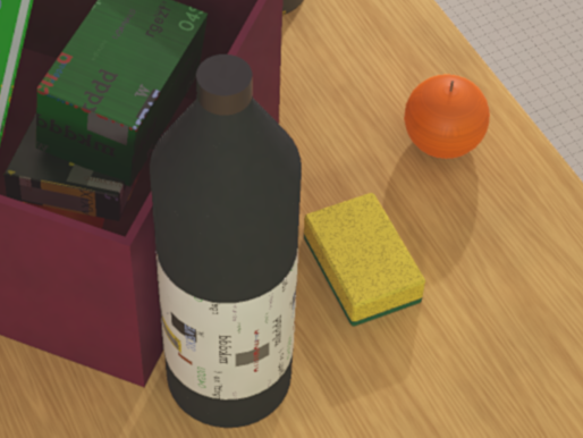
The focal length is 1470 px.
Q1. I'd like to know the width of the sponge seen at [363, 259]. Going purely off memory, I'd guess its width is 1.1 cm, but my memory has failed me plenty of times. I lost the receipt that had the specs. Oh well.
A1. 6.2 cm

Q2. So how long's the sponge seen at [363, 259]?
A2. 9.2 cm

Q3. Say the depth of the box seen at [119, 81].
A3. 100 cm

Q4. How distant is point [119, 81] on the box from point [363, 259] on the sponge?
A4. 21.9 cm

